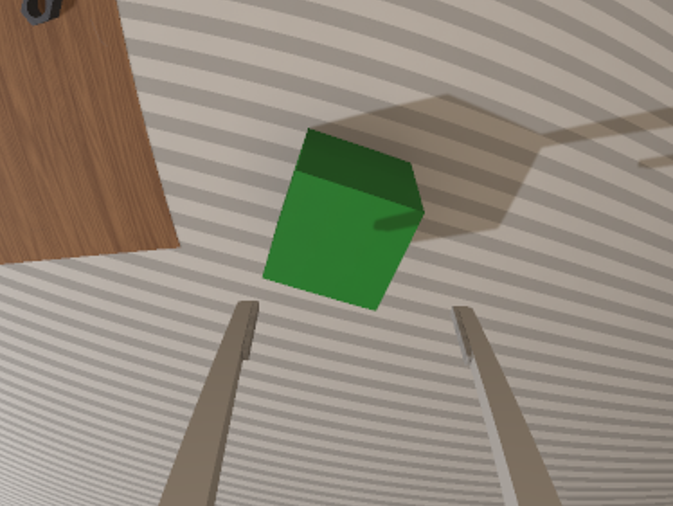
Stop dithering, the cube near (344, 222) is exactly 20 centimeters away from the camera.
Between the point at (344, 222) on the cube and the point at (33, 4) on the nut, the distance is 20 centimeters.
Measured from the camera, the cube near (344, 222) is 20 centimeters away.
